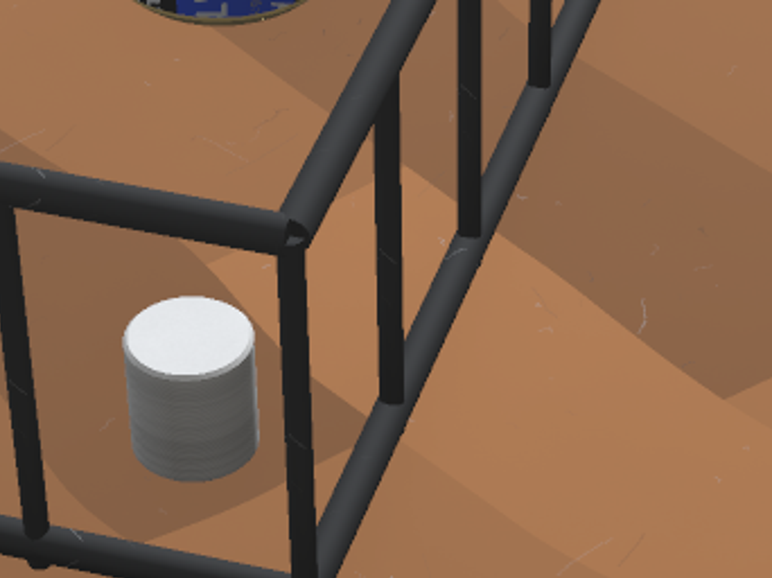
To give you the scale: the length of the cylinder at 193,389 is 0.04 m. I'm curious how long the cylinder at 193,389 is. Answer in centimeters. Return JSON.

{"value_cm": 4}

